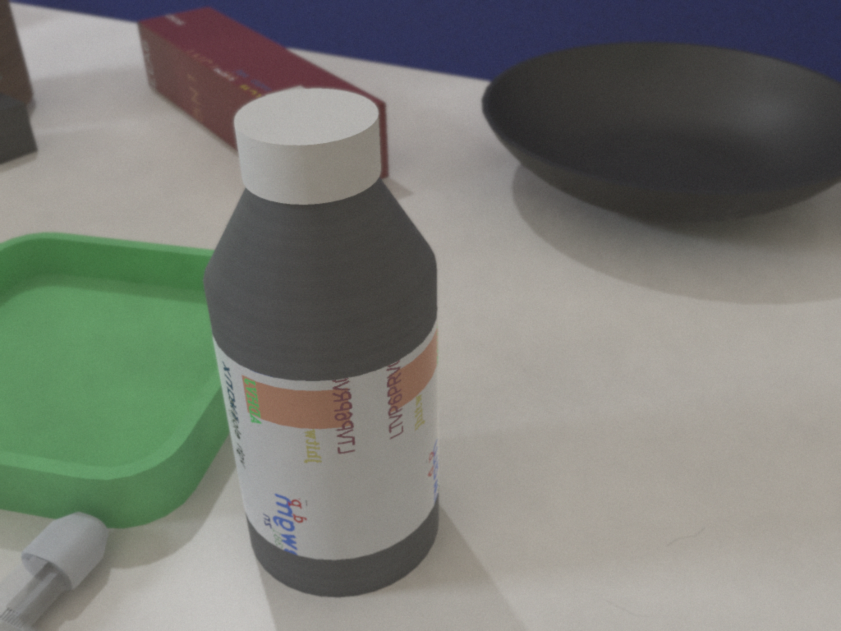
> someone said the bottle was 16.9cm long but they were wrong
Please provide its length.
~12.8cm
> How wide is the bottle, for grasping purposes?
~5.1cm
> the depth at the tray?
~31cm
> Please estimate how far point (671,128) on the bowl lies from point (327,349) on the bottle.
~33.1cm
